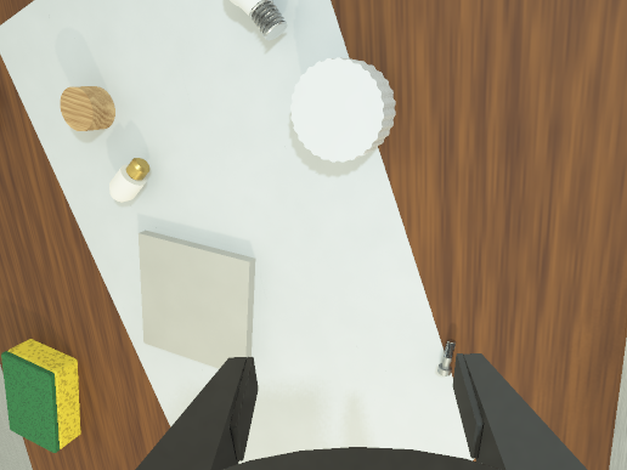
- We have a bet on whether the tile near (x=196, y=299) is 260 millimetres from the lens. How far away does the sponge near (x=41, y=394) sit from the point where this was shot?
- It's 486 millimetres away.
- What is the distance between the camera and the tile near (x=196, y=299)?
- 402 millimetres or so.
